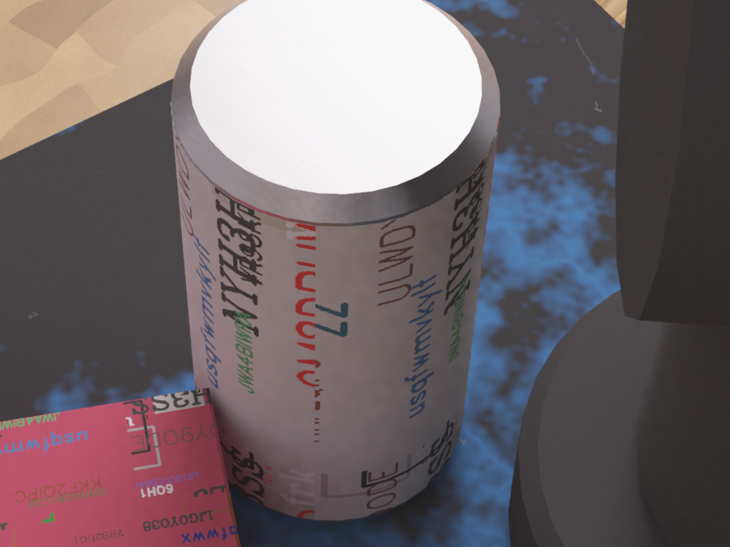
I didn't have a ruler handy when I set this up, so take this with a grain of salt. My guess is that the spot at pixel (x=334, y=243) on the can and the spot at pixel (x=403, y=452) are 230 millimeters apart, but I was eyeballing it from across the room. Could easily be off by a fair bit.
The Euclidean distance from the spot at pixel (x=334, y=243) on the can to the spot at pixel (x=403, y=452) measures 86 millimeters.
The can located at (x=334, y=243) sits 362 millimeters from the camera.
